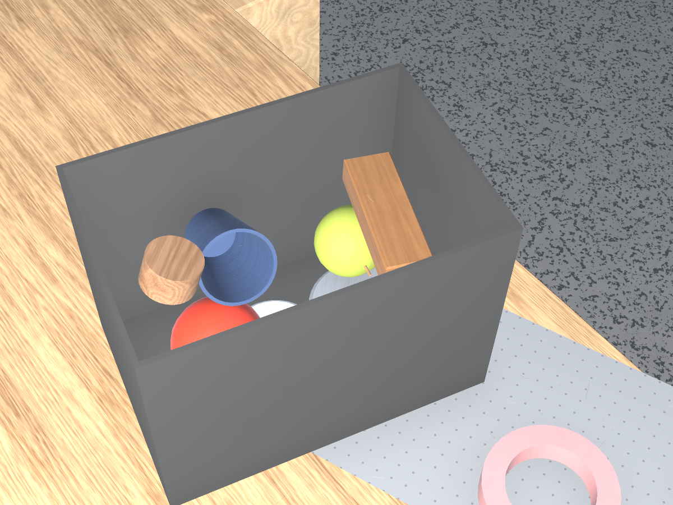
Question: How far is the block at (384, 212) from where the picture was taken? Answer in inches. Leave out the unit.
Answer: 32.6

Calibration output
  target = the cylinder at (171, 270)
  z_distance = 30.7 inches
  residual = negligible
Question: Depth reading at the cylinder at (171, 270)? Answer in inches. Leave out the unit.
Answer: 30.7

